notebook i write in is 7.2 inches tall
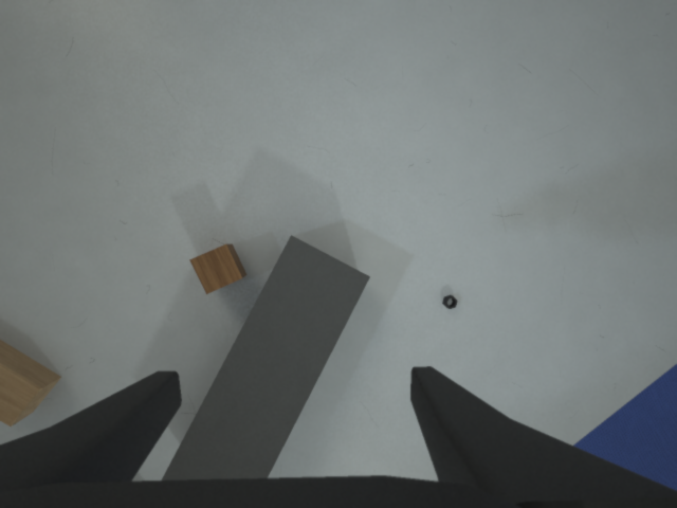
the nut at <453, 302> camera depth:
10 inches
